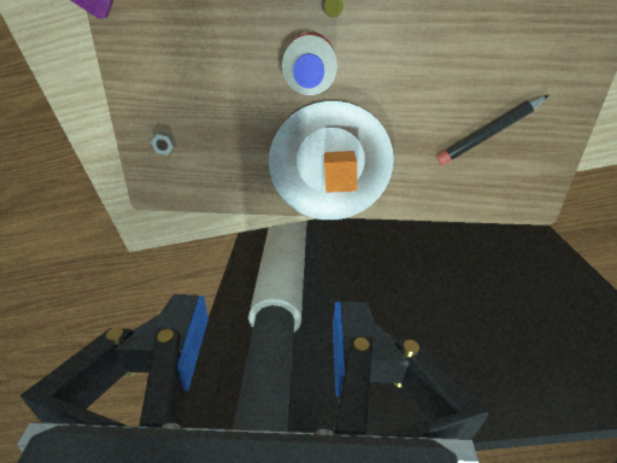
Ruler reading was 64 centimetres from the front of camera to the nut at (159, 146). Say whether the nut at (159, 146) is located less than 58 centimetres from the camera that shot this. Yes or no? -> No.
